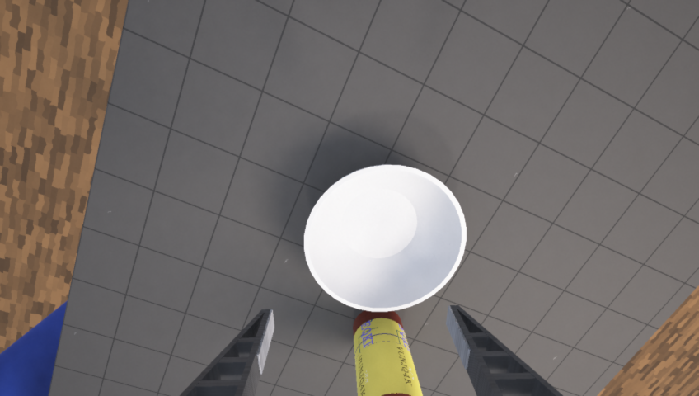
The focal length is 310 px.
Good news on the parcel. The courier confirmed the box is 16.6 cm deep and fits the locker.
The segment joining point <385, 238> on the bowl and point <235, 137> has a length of 13.7 cm.
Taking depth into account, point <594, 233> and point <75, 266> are 43 cm apart.
